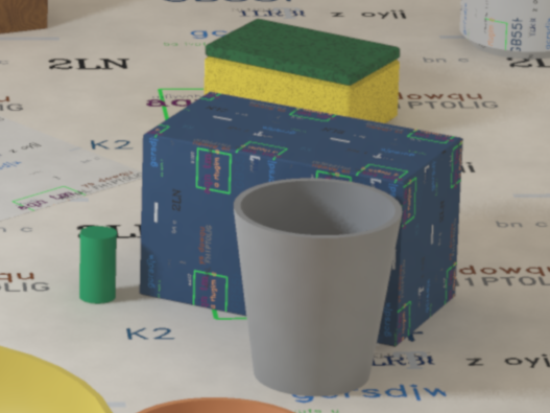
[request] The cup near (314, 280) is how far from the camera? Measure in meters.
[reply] ~1.68 m.
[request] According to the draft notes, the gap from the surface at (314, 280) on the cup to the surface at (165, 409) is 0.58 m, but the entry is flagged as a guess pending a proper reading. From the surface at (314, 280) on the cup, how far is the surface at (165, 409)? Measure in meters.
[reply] ~0.09 m.
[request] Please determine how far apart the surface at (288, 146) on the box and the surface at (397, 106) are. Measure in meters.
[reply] ~0.28 m.
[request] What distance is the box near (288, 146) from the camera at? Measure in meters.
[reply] ~1.78 m.
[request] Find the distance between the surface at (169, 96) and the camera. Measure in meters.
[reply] ~2.07 m.
